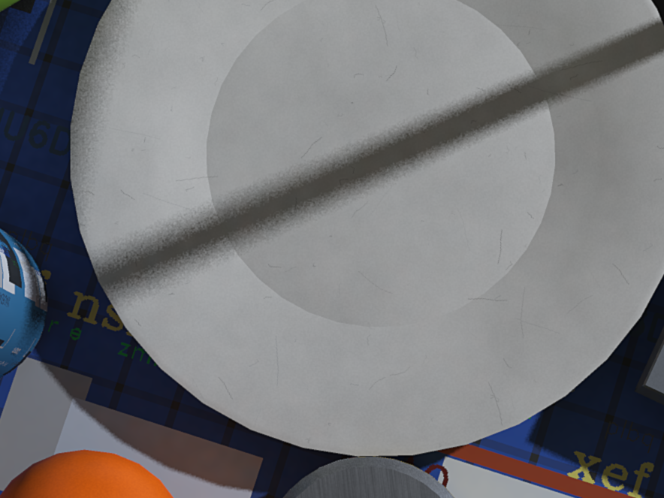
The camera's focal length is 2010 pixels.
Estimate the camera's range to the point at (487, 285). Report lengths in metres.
0.807

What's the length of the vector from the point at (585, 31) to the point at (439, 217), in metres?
0.095

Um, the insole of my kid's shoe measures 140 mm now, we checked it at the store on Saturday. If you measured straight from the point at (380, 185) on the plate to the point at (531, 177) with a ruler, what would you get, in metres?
0.061

